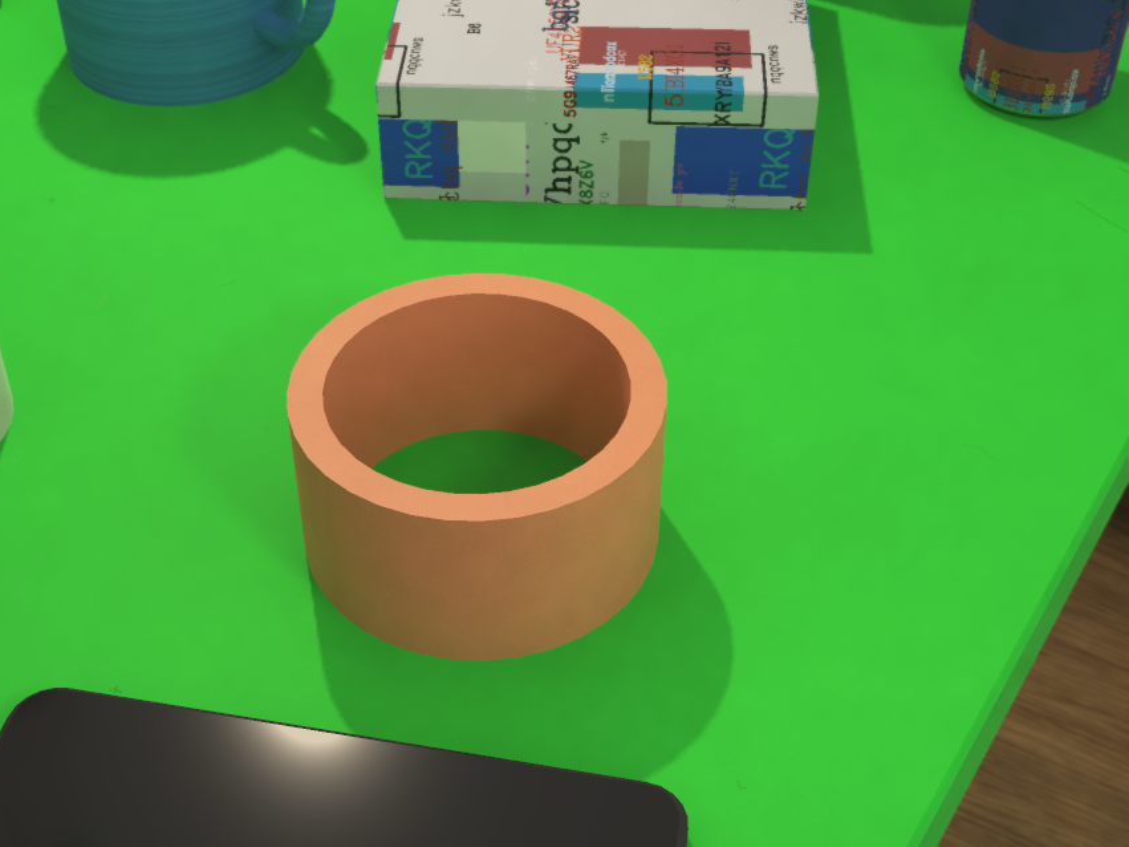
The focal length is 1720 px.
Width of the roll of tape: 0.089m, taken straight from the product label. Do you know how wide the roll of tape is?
0.089m
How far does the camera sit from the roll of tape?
approx. 0.395m
